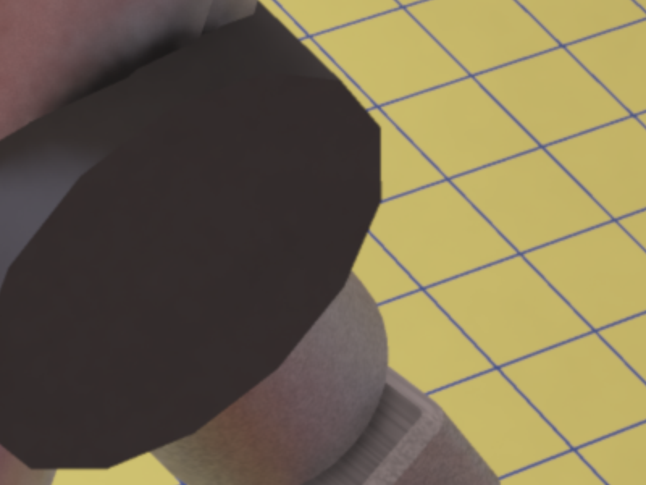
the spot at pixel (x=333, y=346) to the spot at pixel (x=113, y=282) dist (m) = 0.131
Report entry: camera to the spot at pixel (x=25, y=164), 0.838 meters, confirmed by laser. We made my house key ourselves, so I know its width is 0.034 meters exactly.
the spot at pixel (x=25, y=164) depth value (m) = 0.838
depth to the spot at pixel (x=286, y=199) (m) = 0.881
